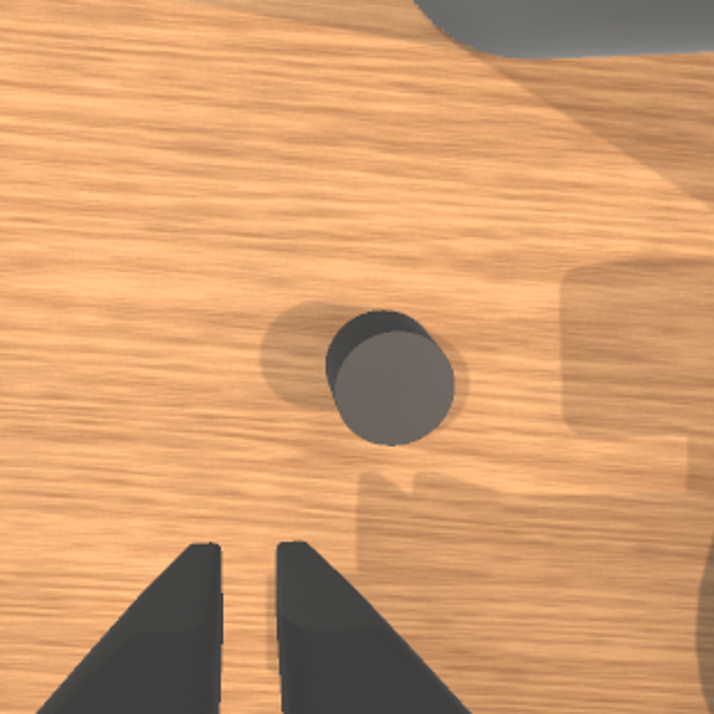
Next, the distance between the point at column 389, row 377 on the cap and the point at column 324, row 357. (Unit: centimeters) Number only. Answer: 1.9
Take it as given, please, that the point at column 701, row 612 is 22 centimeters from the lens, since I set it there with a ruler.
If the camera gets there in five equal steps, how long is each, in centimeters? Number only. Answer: 4.4
